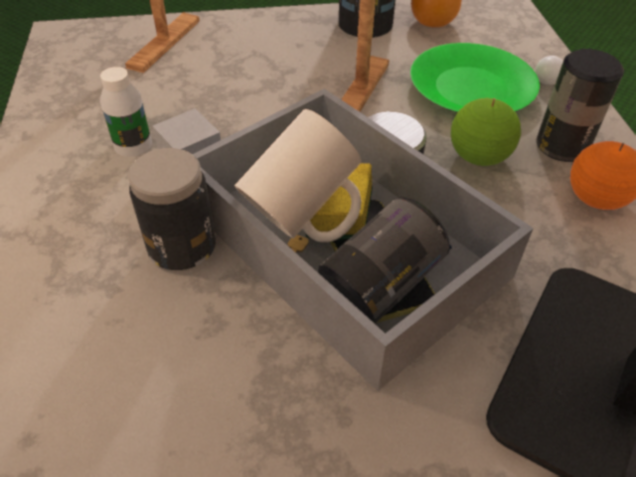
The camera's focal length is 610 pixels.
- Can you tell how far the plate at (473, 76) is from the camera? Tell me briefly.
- Along the camera's viewing axis, the plate at (473, 76) is 88 centimeters out.
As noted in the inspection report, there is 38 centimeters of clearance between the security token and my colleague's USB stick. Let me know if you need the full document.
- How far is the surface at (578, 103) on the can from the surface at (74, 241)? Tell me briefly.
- The surface at (578, 103) on the can and the surface at (74, 241) are 58 centimeters apart.
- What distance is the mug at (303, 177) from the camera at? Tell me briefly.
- The depth of the mug at (303, 177) is 57 centimeters.
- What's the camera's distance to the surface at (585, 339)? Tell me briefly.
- Seen from the camera, the surface at (585, 339) lies at a depth of 58 centimeters.
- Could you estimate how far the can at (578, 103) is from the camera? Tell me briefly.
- The can at (578, 103) is at a depth of 70 centimeters.
